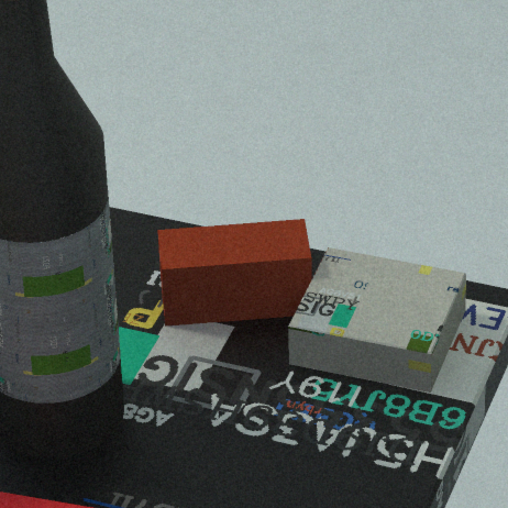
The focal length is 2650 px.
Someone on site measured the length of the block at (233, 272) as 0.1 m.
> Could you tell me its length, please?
0.1 m
